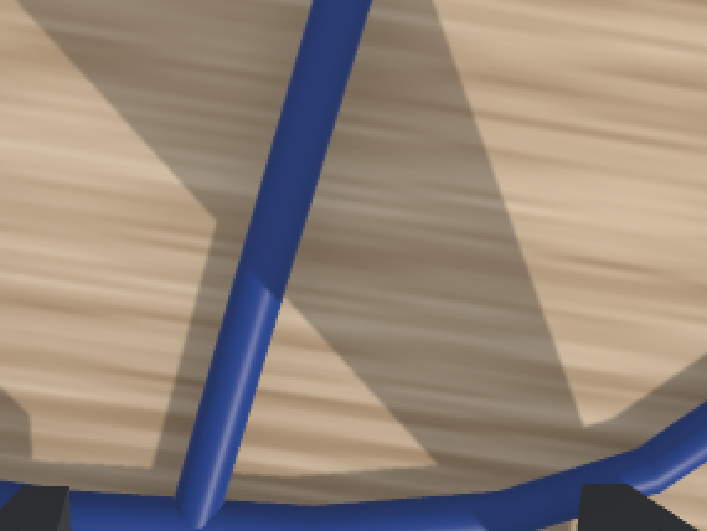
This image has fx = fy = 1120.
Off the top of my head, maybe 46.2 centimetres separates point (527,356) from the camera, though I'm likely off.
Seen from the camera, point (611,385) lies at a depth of 11.3 centimetres.
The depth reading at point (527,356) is 11.1 centimetres.
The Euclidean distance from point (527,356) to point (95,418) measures 4.3 centimetres.
